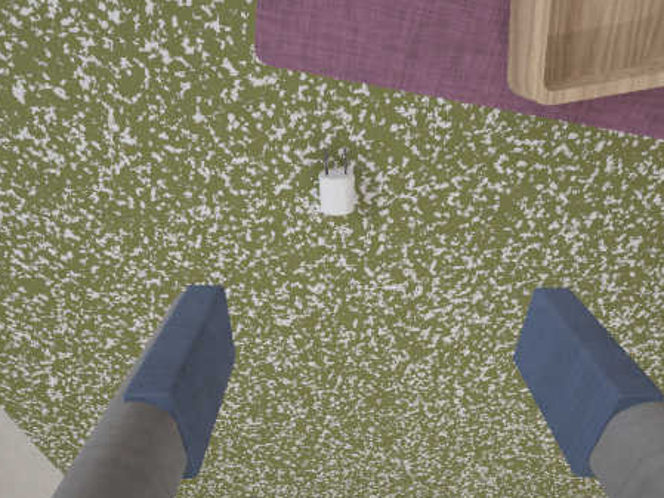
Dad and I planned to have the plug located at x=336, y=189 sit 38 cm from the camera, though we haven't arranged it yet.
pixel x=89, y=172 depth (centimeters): 26.6
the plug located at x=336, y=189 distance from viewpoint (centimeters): 24.7
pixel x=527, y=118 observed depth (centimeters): 24.3
